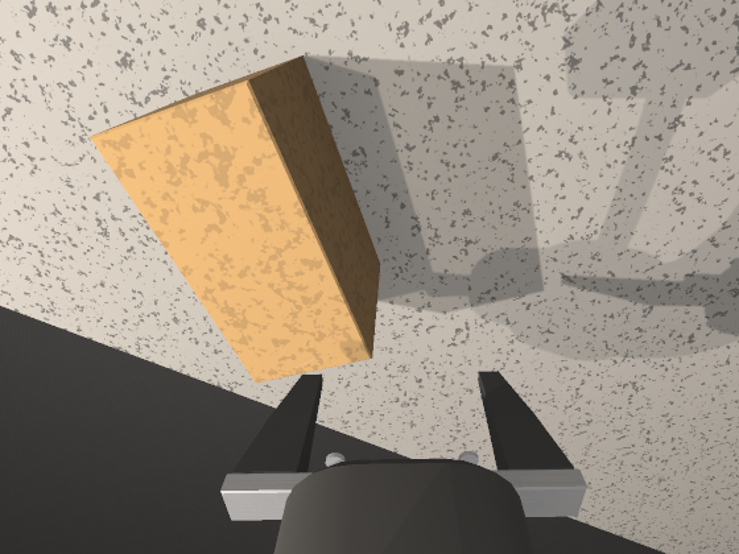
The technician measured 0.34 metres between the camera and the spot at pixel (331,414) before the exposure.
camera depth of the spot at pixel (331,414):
0.34 metres
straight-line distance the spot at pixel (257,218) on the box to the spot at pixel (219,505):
2.09 metres
